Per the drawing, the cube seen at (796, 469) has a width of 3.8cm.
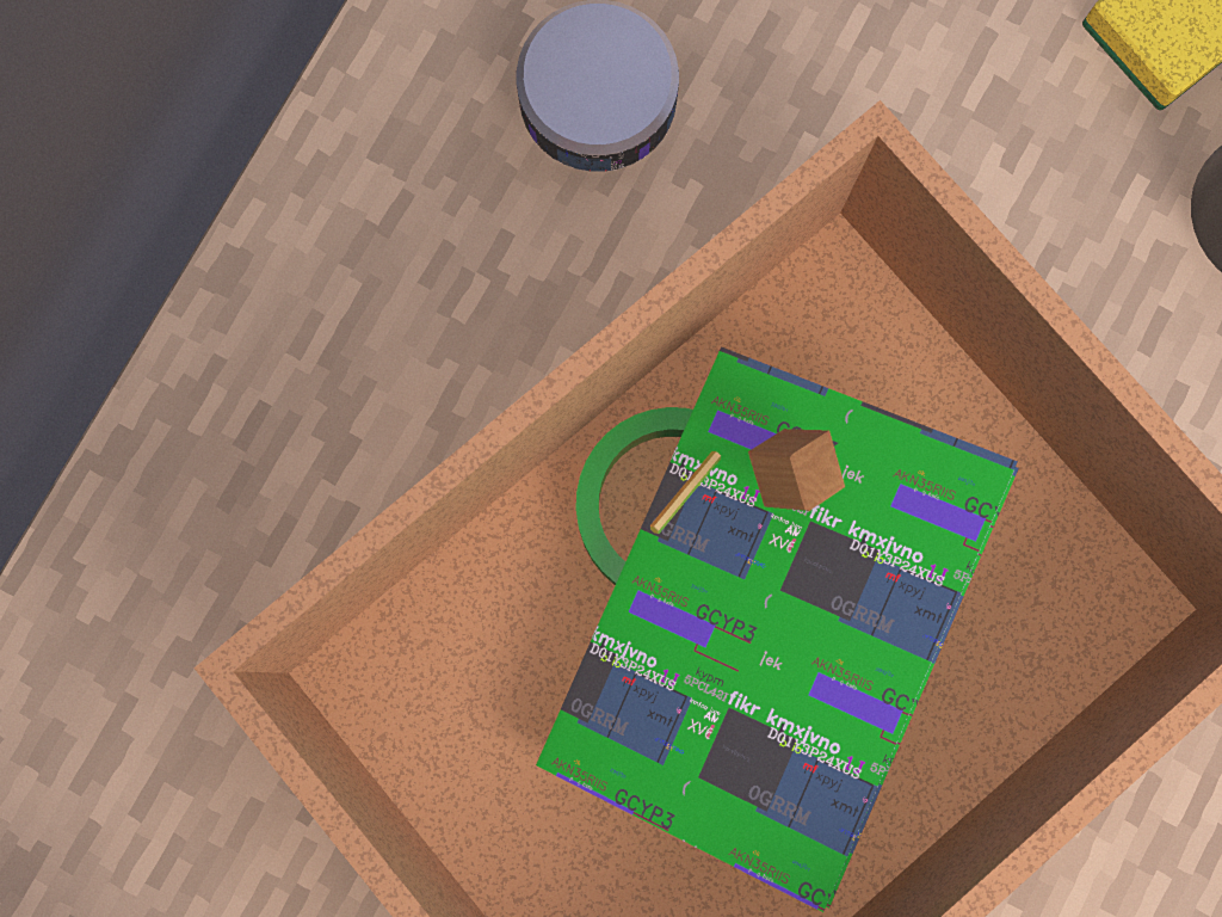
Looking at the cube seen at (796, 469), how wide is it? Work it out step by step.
Physical size ≈ 3.8 cm (your figure)
No estimate is needed, so the answer is 3.8 cm.
